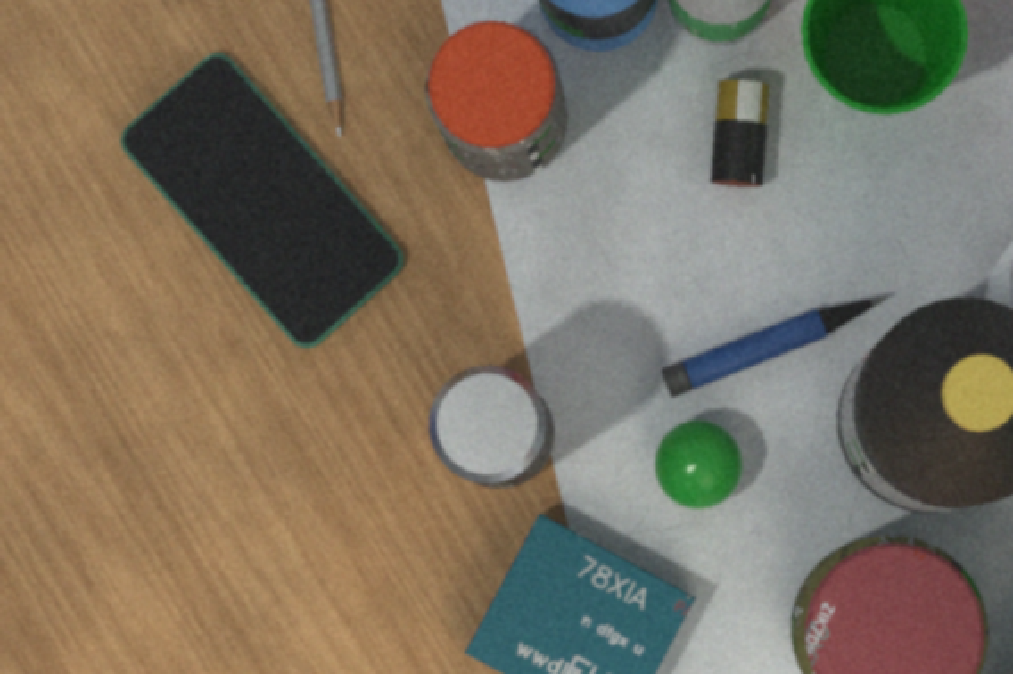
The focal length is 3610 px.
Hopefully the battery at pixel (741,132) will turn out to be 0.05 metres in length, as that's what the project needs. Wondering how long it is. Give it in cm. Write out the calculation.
Depth ≈ 175.2 cm
Edge pixels: (736, 186), (744, 79)
Apparent size = √((744 − 736)² + (186 − 79)²) = 107 px
Physical size = depth × apparent size / focal length = 175.2 × 107 / 3610 = 5.2 cm
